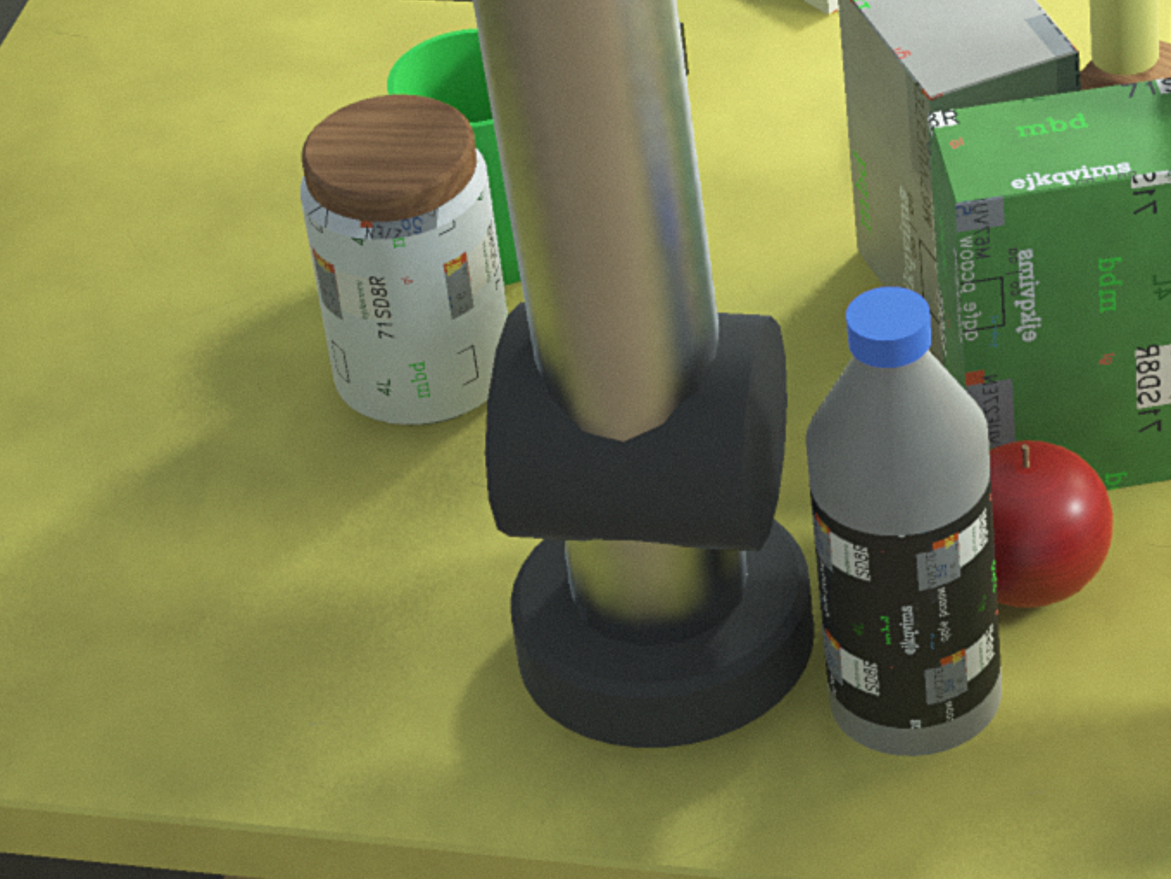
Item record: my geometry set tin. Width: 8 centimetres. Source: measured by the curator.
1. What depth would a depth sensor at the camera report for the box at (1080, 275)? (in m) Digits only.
1.64
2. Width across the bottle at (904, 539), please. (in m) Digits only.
0.07
